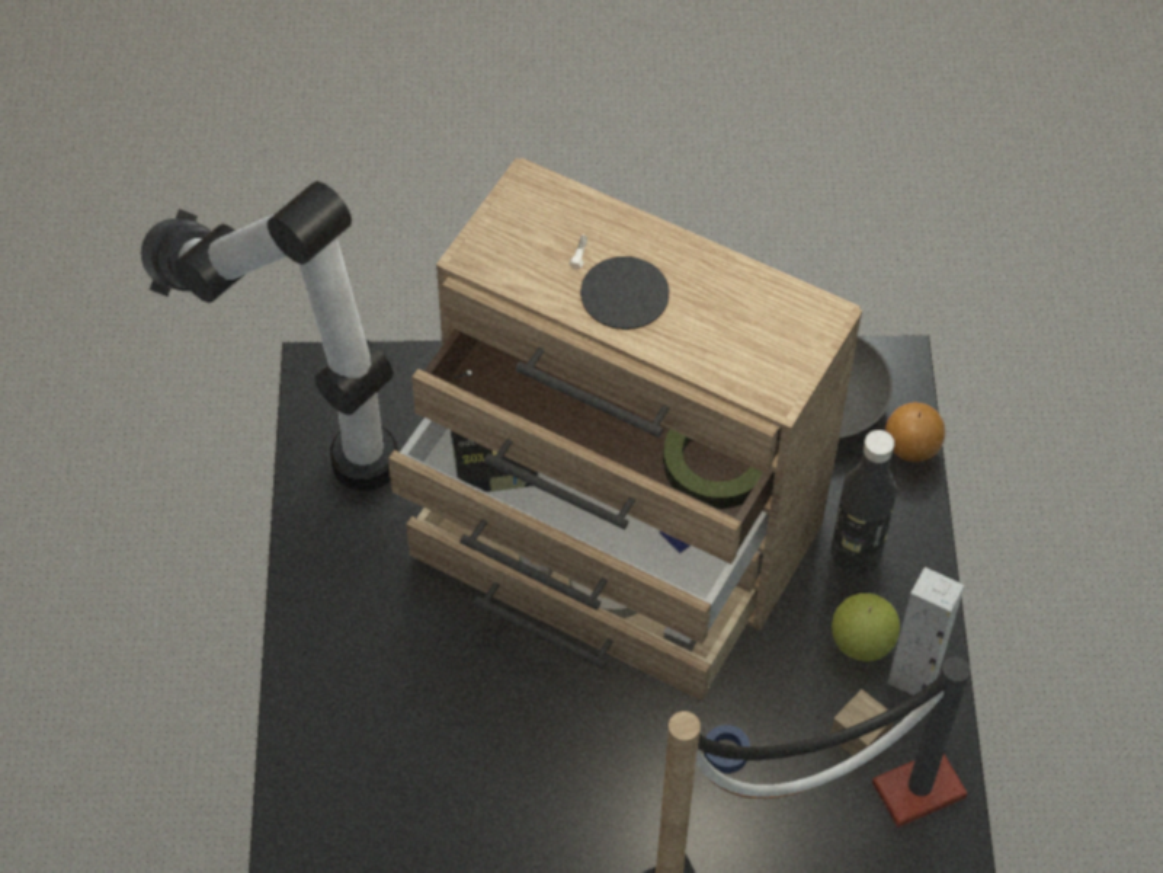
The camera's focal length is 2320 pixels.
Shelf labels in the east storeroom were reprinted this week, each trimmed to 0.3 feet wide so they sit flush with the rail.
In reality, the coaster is 0.3 feet wide.
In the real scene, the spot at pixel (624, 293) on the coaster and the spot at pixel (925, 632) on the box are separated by 1.6 feet, point to point.
